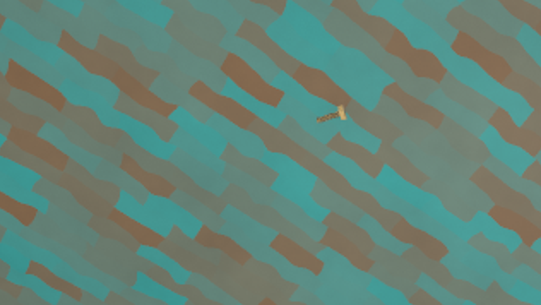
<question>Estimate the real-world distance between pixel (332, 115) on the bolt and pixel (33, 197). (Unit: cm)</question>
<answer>22.3</answer>
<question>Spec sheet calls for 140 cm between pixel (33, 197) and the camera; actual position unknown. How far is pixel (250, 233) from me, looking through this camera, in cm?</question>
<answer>43.7</answer>
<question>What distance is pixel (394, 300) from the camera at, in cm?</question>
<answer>43.6</answer>
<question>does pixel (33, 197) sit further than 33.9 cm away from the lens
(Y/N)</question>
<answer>Y.</answer>
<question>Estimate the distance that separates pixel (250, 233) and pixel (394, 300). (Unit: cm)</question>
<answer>11.8</answer>
